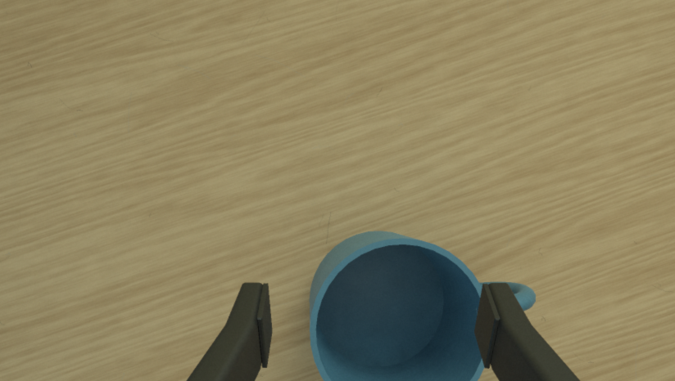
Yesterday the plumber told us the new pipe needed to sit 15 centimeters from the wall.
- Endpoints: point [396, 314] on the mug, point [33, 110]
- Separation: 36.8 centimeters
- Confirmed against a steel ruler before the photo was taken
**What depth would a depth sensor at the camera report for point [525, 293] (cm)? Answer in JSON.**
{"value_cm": 39.1}

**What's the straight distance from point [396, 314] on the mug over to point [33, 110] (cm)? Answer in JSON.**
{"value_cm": 36.8}

